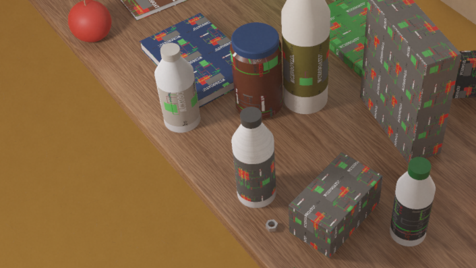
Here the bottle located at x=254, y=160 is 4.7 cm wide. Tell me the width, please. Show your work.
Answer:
Physical size = 4.7 cm (given)
There's nothing to calculate: the width is 4.7 cm.
